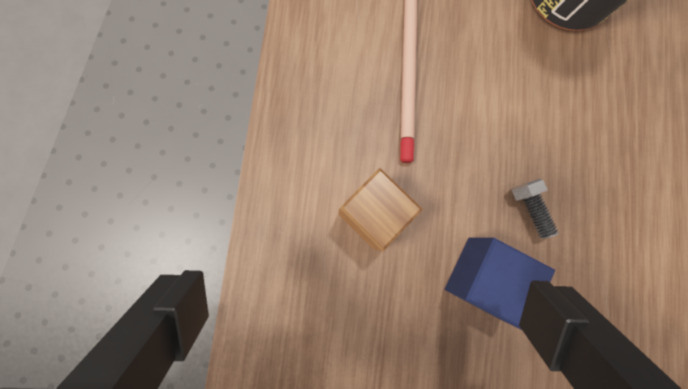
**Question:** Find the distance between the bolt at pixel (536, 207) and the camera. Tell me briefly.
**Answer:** Close to 17.5 centimeters.

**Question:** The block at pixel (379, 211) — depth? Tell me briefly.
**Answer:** About 14.3 centimeters from the camera.

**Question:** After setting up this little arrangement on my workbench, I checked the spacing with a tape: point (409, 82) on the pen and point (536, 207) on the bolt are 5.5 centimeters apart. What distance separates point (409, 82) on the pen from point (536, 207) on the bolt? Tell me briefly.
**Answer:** Using the given value, 5.5 centimeters.

